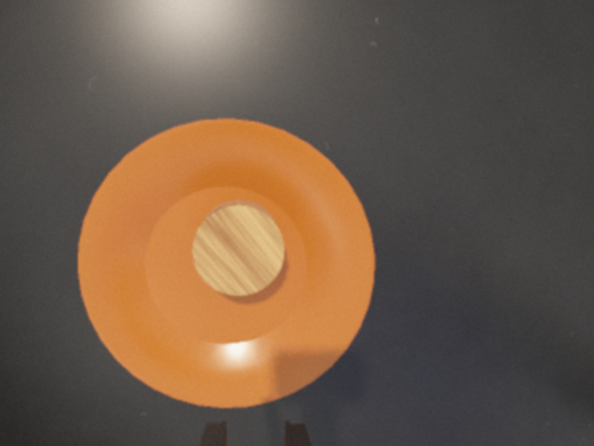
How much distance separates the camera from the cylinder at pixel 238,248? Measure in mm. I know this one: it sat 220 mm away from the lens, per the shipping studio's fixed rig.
220 mm.
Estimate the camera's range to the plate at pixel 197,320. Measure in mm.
About 255 mm.
